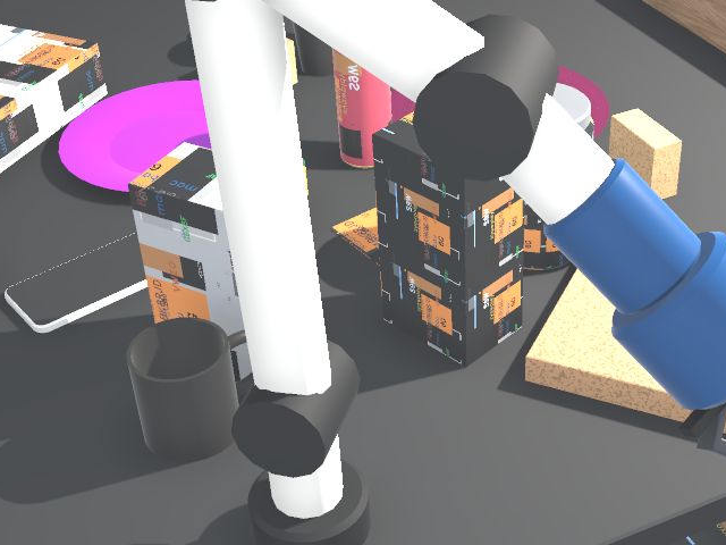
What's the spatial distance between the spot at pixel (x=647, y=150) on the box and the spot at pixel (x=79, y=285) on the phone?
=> ~20.5in
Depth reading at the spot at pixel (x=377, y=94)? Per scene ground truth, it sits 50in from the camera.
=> 50in
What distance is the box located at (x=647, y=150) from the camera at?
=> ~47.7in
